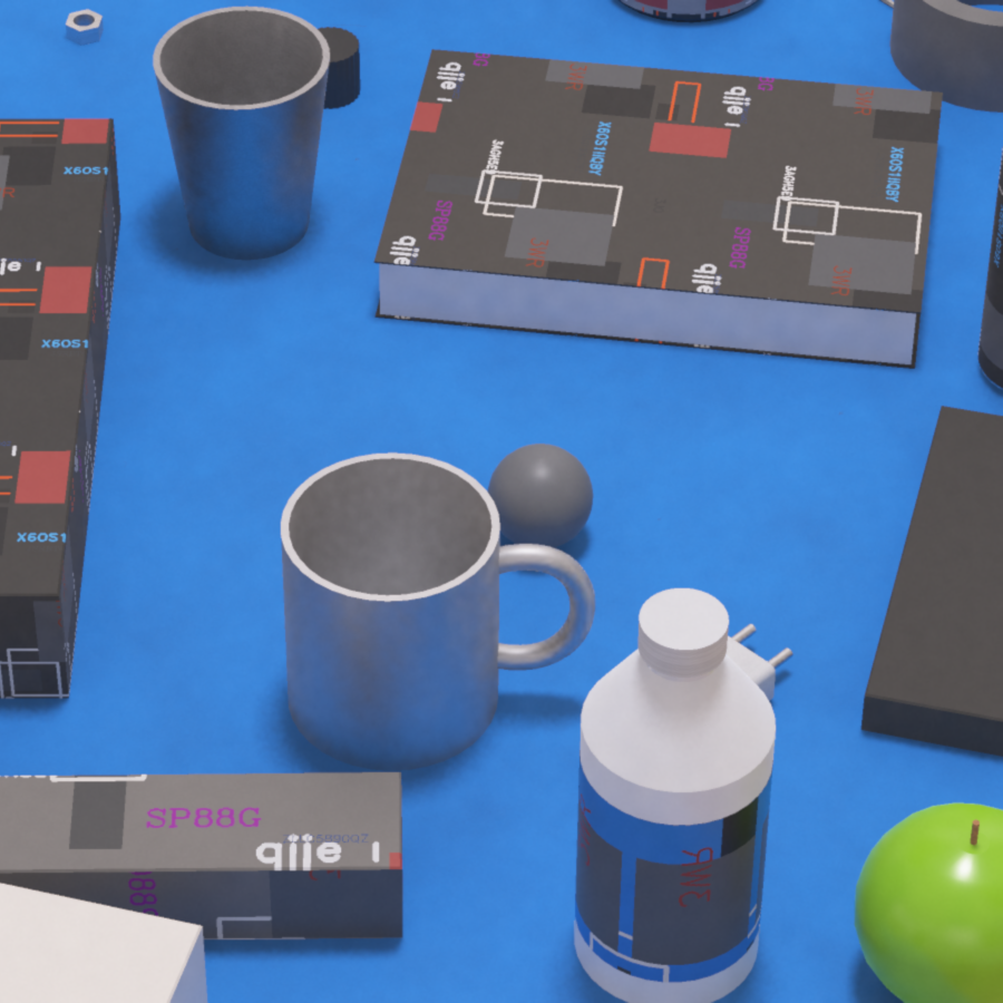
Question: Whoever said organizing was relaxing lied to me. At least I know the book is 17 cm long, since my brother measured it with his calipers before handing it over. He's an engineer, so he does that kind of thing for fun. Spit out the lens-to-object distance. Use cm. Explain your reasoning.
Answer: Physical span = 17.0 cm, as given
Opposite edges: (395, 180), (928, 230)
Span in the image = √((928 - 395)² + (230 - 180)²) = 535 px
Focal length ≈ 3770 px
Distance from the camera = focal length × physical span / span in the image = 3770 × 17.0 / 535 = 119.8 cm
